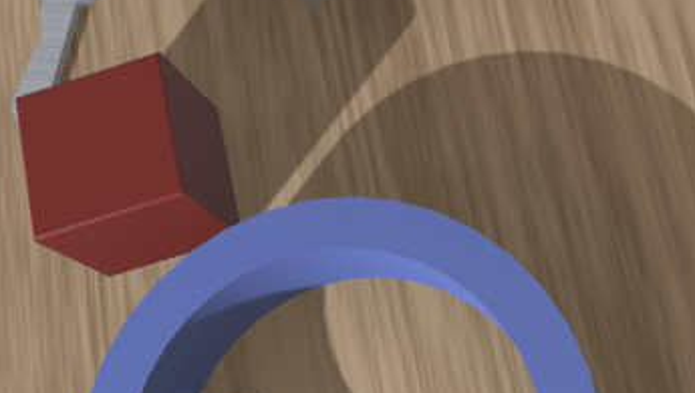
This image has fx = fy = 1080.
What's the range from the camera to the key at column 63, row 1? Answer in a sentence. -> Relative to the camera, the key at column 63, row 1 sits at a depth of 259 millimeters.
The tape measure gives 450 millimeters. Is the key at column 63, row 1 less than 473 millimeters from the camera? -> yes
